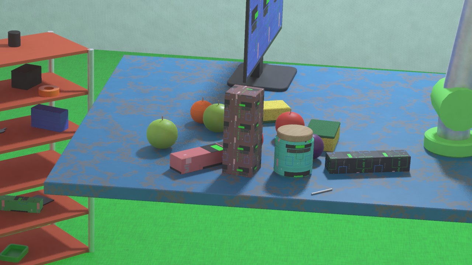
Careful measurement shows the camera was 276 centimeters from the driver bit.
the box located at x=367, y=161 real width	5 centimeters
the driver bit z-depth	276 centimeters
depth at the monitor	337 centimeters
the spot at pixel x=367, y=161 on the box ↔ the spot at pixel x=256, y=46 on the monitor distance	63 centimeters
